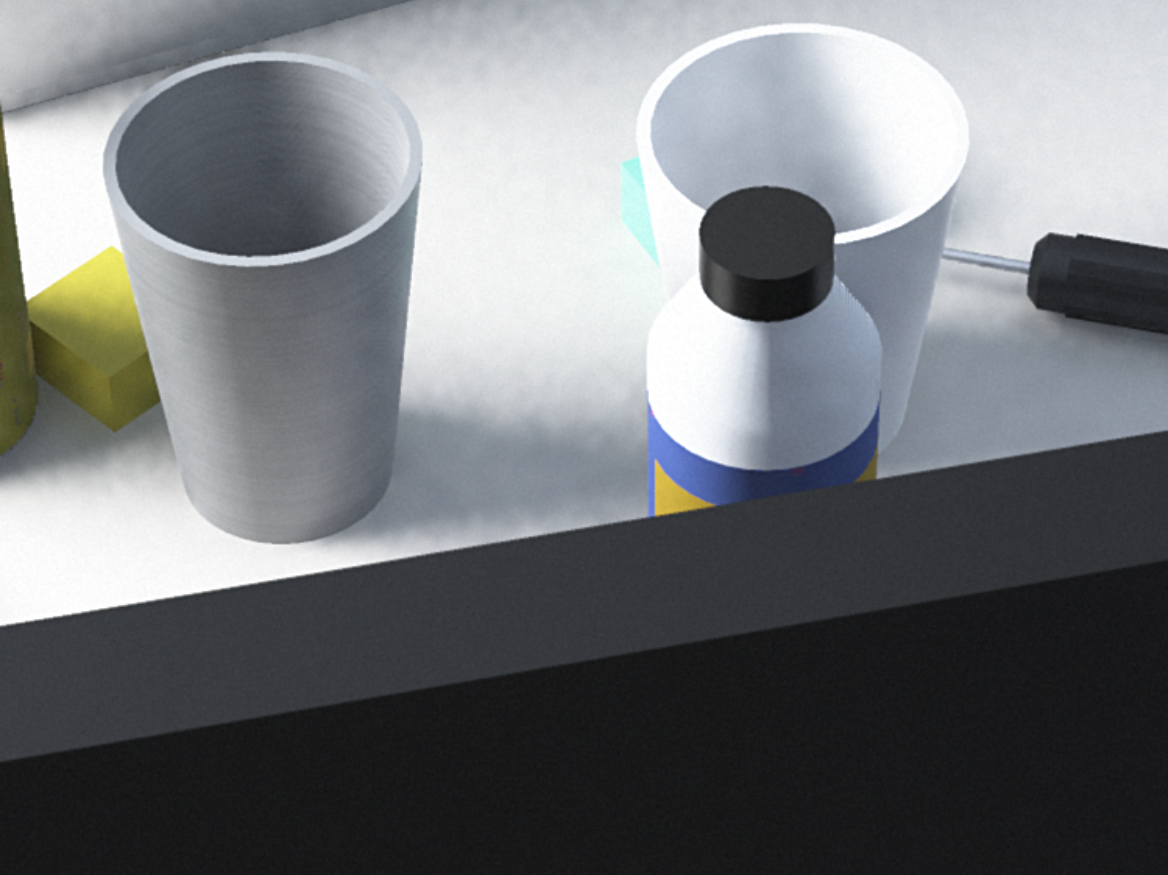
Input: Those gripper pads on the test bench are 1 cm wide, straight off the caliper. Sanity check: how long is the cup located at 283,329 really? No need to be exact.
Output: 12 cm
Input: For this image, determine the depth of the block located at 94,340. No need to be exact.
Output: 110 cm
